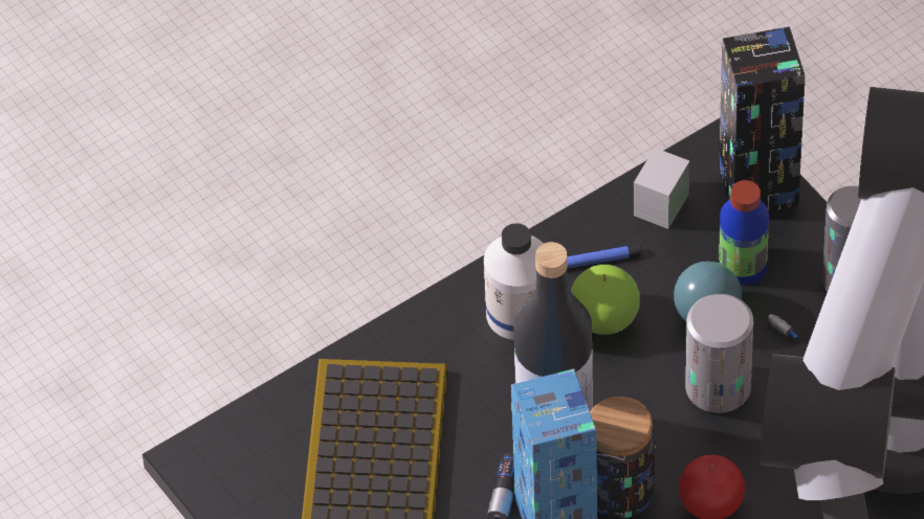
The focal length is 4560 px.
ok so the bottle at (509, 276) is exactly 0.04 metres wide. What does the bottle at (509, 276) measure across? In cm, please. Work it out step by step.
Real span ~ 4.0 cm (your figure)
Answer: 4.0 cm
